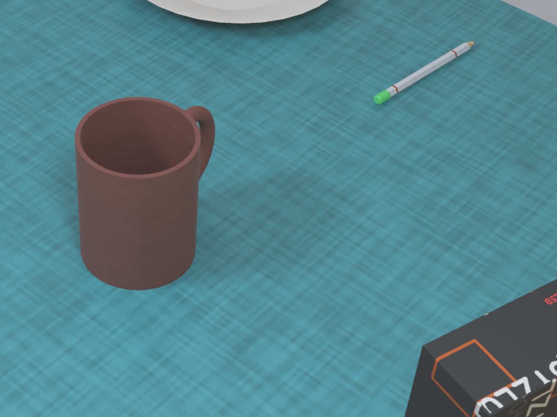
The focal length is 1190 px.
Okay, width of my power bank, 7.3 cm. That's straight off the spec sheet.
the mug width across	7.2 cm
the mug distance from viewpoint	68.6 cm
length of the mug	11.7 cm
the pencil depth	89.3 cm
